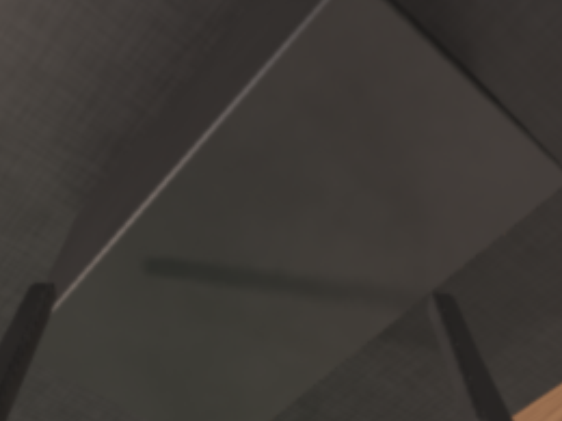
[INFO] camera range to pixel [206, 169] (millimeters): 153
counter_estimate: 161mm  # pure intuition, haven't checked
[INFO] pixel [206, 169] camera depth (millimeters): 153
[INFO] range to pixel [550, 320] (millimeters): 293
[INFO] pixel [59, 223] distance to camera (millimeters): 252
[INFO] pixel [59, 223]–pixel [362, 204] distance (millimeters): 147
